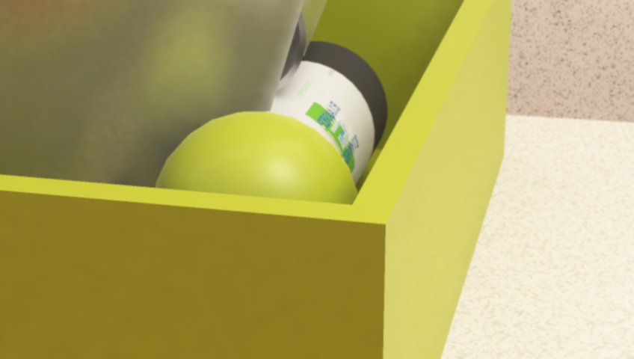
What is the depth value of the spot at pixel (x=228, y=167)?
20.2 inches.
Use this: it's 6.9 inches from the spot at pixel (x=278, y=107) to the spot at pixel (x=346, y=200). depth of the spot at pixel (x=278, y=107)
28.9 inches.
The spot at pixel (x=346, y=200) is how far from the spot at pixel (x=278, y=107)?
6.9 inches.
